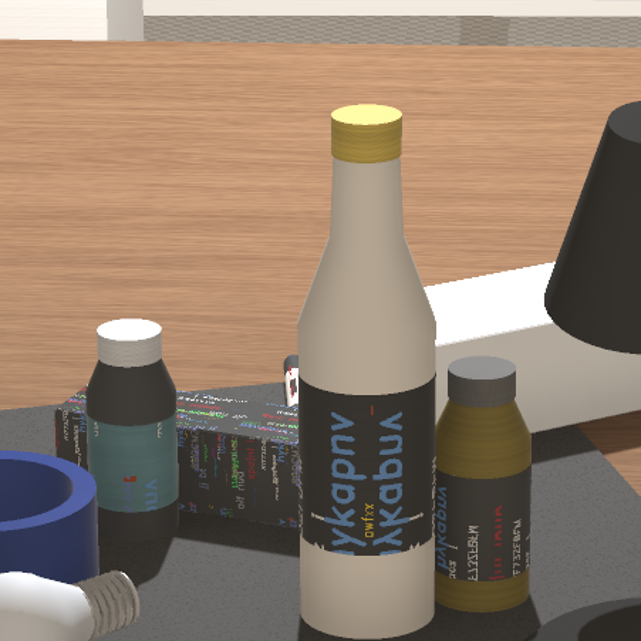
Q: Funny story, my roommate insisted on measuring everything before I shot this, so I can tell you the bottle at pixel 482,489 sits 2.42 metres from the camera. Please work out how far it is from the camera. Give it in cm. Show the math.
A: Distance from the camera ≈ 242.0 cm (your figure)
So the depth is 242.0 cm.
